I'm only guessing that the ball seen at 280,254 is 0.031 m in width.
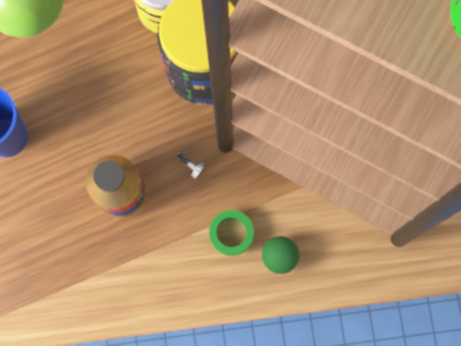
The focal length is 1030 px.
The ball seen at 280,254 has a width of 0.038 m.
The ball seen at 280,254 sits 1.065 m from the camera.
